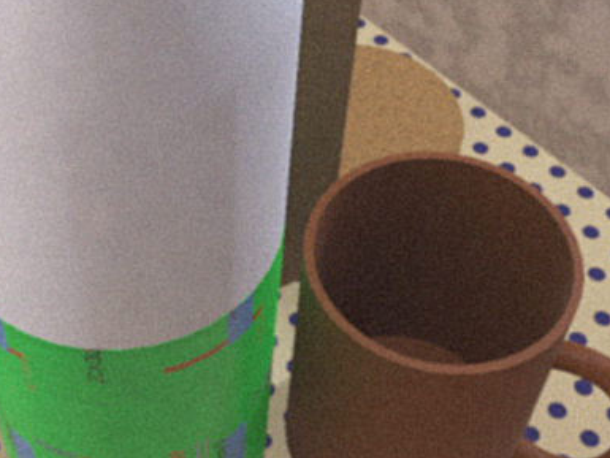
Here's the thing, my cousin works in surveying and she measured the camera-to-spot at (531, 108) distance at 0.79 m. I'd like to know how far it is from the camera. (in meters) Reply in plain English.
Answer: It's 0.79 m away.
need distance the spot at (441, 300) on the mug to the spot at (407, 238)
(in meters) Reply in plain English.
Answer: Straight line: 0.038 m.
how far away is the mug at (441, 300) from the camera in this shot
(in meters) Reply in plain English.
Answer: 0.465 m from the camera.
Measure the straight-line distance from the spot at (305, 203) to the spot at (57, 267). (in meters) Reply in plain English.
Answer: Straight line: 0.209 m.
